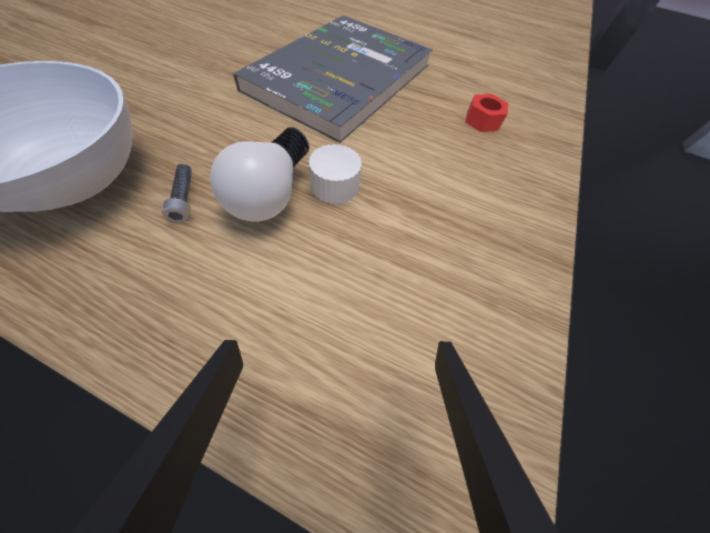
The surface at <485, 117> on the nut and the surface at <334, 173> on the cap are 194 mm apart.
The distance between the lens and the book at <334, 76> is 313 mm.
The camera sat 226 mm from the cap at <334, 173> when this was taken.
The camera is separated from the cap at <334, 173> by 226 mm.
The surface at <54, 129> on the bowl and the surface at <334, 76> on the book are 269 mm apart.
